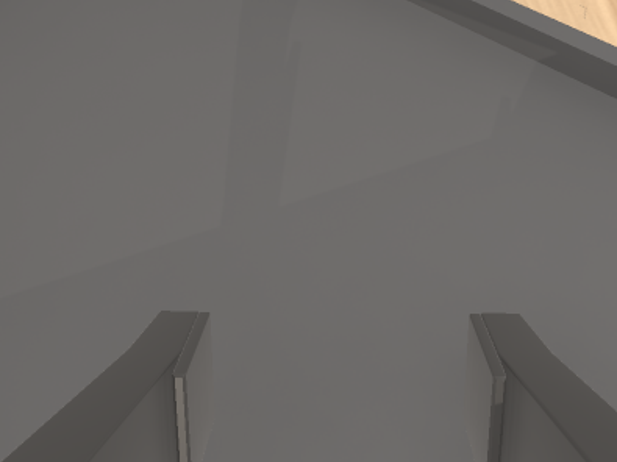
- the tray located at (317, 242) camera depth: 7 inches.
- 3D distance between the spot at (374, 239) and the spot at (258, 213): 1 inch.
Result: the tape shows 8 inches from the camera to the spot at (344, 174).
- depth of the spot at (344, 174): 8 inches.
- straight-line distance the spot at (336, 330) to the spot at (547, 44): 3 inches.
